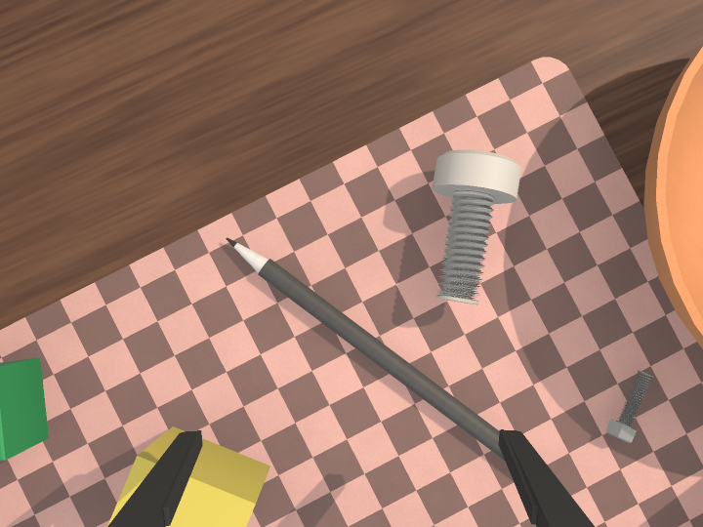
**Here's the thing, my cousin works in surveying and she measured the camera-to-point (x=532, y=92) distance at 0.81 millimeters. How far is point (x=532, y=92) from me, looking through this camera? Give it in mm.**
I think there's been a mix-up: it looks like 235 millimeters, not 0.81 millimeters.

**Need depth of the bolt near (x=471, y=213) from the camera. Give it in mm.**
210 millimeters

